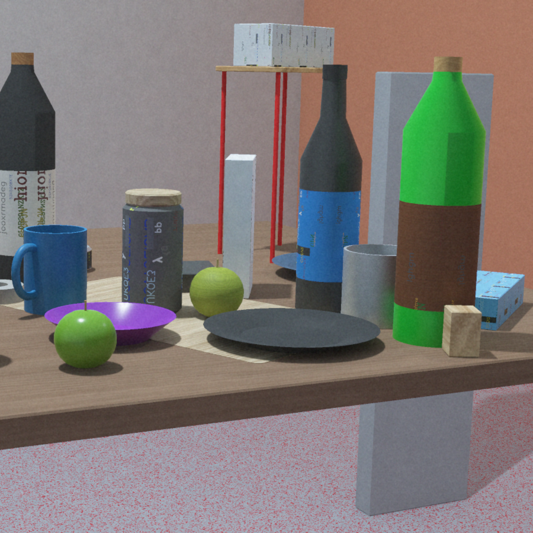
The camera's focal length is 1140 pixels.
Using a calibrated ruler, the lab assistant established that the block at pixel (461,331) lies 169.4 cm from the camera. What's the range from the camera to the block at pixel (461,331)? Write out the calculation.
Depth = 169.4 cm (your figure)
There's nothing to calculate: the depth is 169.4 cm.
